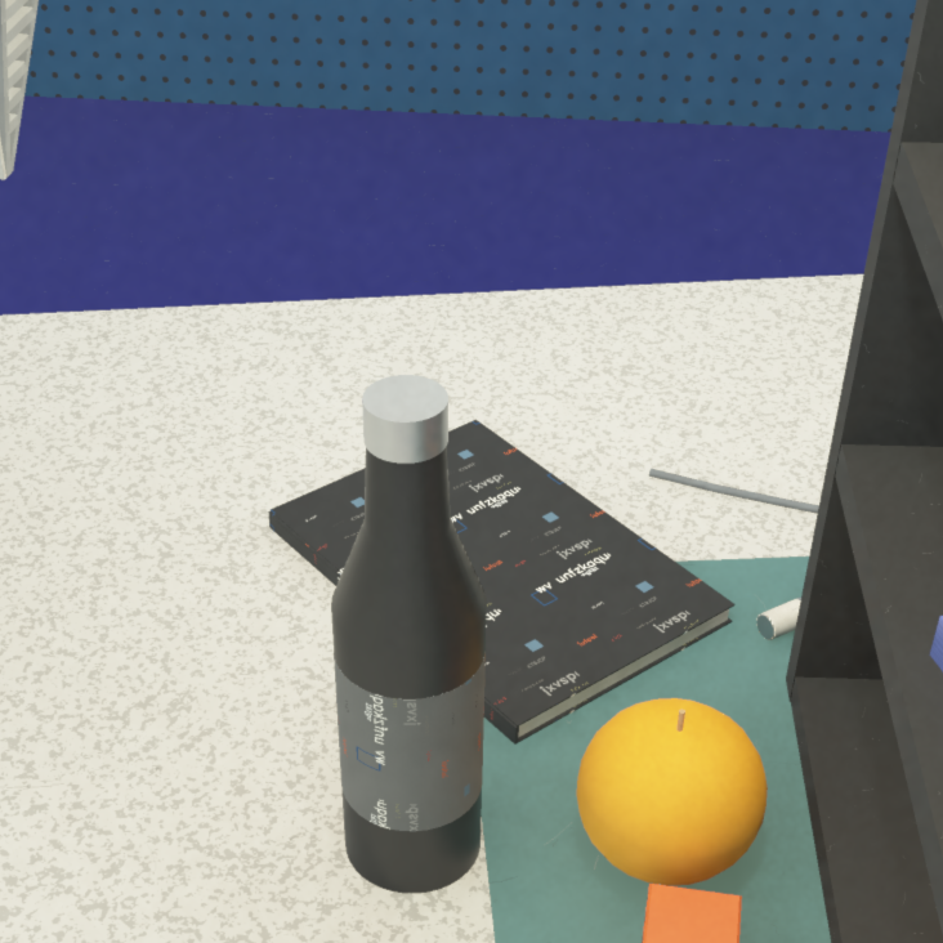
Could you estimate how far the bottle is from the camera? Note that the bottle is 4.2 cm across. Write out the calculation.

Physical span = 4.2 cm (as stated)
Opposite edges: (333, 634), (485, 634)
Span in the image = 485 - 333 = 152 px
Focal length: about 1620 px
Distance = focal length * physical span / span in the image = 1620 * 4.2 / 152 = 44.8 cm
